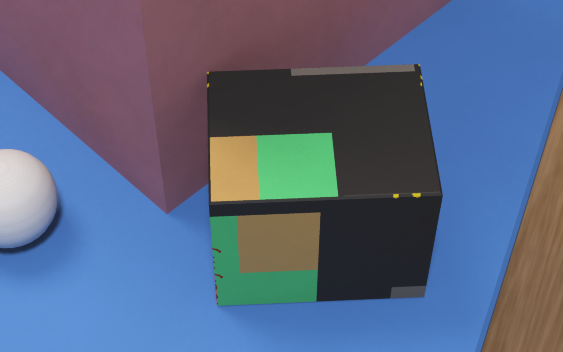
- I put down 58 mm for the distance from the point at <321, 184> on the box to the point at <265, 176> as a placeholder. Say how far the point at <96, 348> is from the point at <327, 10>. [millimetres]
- 167 mm
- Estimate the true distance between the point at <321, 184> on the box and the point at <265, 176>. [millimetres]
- 20 mm
